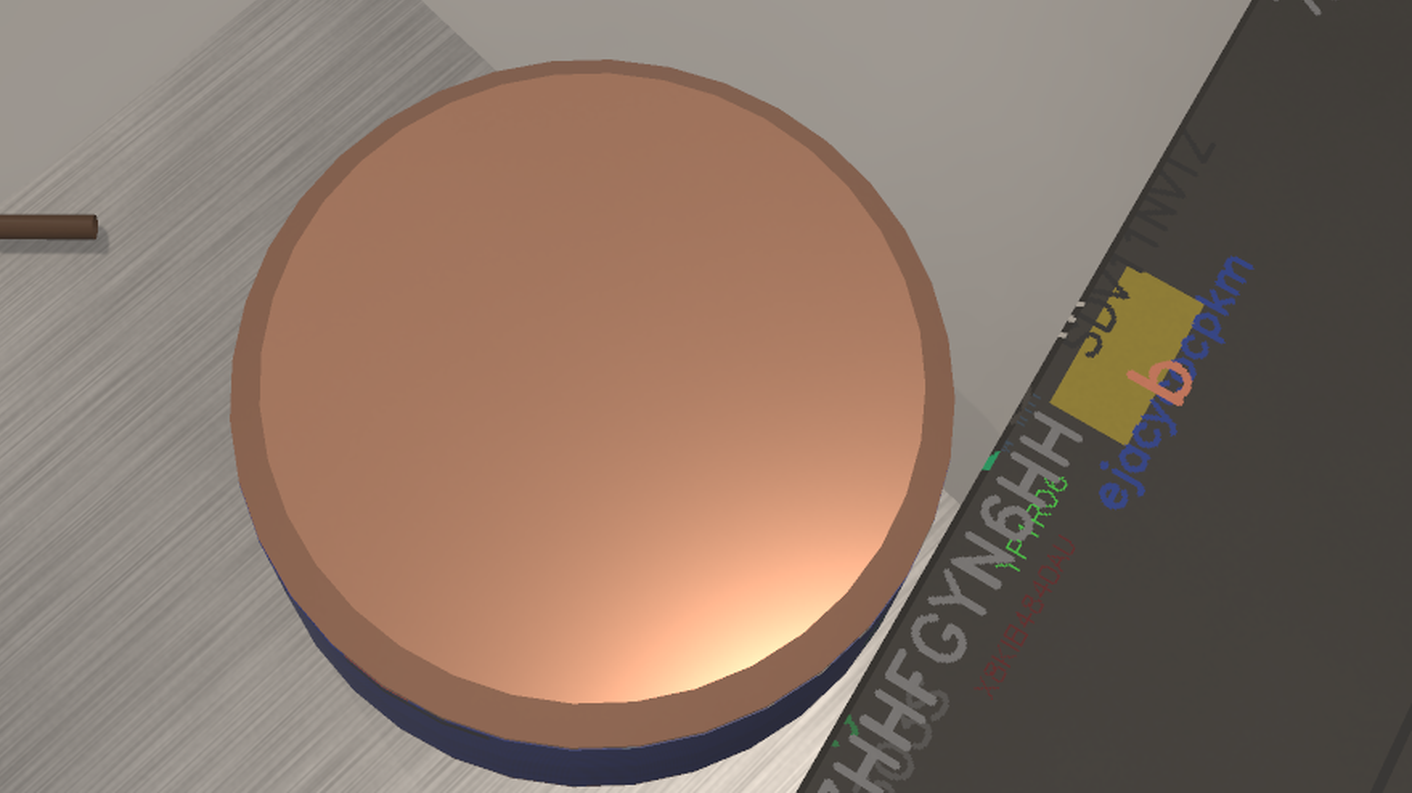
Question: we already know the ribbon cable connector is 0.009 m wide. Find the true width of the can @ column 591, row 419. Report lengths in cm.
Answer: 8.4 cm.

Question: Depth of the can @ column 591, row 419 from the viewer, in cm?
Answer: 24.6 cm.

